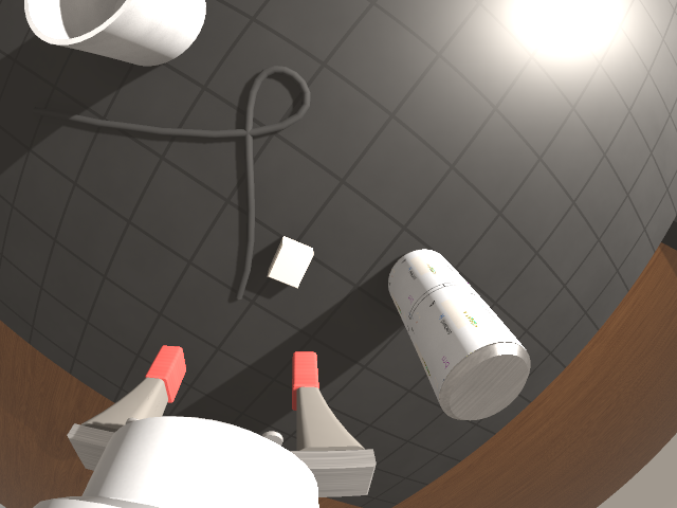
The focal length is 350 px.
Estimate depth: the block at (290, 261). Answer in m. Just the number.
0.252

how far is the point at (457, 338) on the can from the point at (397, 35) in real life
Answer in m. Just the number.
0.201

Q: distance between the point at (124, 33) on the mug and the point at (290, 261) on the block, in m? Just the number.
0.183

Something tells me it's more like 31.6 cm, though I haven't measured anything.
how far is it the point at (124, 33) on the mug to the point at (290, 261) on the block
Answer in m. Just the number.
0.183

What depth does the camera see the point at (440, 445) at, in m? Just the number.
0.373

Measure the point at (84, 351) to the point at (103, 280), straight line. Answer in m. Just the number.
0.096

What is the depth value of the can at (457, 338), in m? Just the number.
0.169

